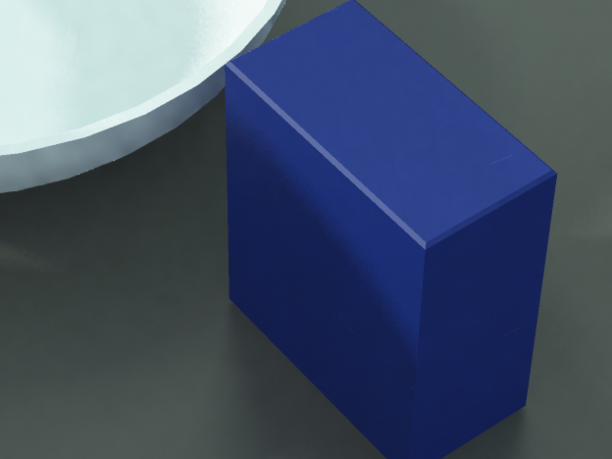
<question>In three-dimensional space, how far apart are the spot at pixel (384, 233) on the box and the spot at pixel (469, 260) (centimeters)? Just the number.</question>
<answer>1.7</answer>
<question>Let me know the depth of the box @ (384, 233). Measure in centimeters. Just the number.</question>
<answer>42.8</answer>
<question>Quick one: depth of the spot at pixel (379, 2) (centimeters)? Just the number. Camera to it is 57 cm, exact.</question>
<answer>57</answer>
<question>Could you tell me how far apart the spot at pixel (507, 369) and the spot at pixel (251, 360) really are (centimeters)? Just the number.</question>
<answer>5.9</answer>
